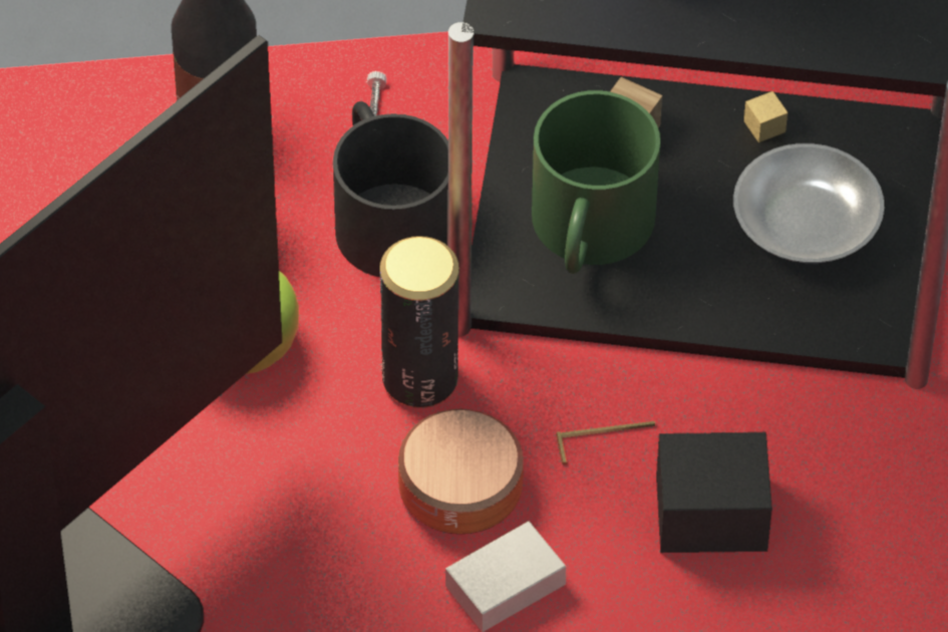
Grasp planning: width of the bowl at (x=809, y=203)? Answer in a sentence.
The width of the bowl at (x=809, y=203) is 0.3 ft.

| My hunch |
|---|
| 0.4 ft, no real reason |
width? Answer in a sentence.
Width-wise, the bowl at (x=809, y=203) comes in at 0.3 ft.

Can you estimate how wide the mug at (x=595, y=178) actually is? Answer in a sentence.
The physical width of the mug at (x=595, y=178) comes out to 0.3 ft.

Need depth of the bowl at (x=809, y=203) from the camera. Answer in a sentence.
The bowl at (x=809, y=203) is at a depth of 10.3 ft.

